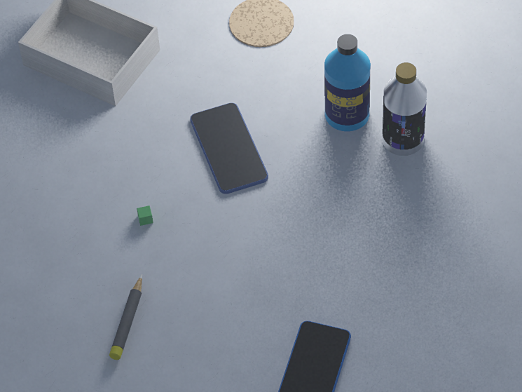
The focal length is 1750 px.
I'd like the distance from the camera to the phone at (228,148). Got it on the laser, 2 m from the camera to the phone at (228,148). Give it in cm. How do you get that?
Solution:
Distance from the camera = 200.0 cm, as given
So the depth is 200.0 cm.
